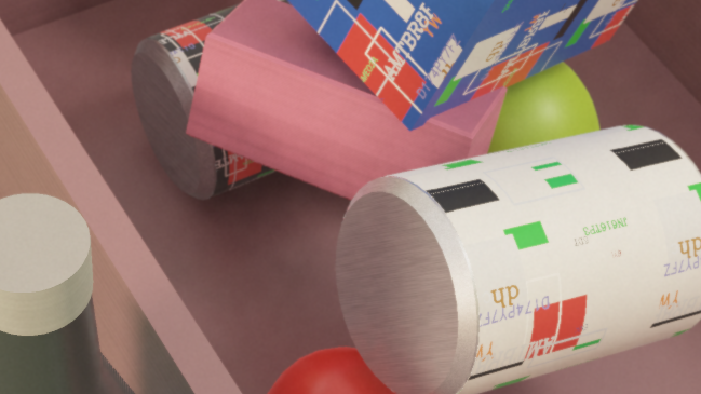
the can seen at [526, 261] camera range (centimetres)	60
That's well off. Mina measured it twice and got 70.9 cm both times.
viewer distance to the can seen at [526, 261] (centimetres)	70.9
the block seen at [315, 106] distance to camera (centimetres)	78.7
